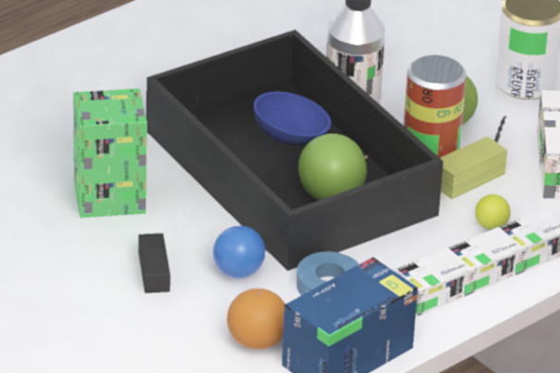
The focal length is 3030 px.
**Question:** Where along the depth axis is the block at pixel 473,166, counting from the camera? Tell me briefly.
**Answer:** Looks like 3.38 m.

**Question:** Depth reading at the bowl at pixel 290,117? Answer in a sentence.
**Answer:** I'd estimate 3.42 m.

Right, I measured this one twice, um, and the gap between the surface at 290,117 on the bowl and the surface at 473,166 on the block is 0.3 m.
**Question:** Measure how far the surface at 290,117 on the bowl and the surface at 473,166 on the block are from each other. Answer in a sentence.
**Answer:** No need to estimate: it's 0.3 m.

